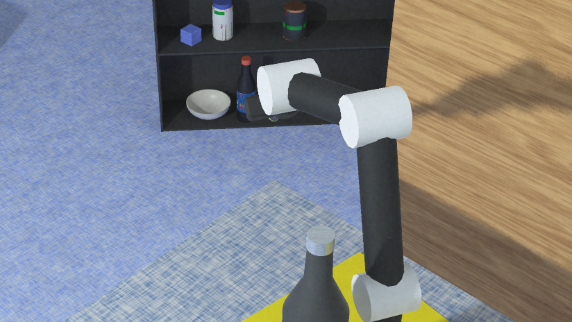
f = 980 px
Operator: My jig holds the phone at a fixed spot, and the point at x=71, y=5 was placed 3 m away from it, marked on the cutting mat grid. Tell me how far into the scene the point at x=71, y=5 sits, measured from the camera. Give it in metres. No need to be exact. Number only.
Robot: 3
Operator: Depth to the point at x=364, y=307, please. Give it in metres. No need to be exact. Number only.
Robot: 0.9
